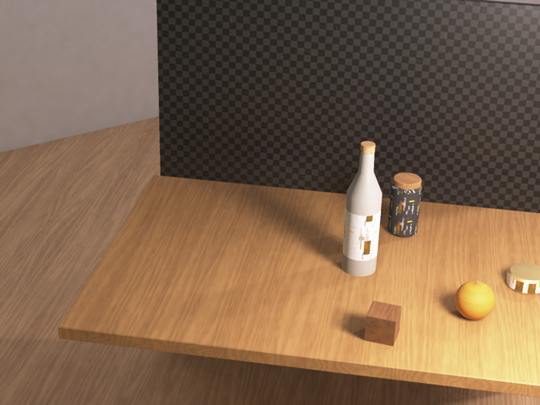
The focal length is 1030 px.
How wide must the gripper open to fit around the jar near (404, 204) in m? ~0.07 m
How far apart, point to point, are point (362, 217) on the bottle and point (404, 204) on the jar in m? ~0.22 m
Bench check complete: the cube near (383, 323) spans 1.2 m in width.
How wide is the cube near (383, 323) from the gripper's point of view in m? 1.2 m can't be right. It looks like about 0.07 m.
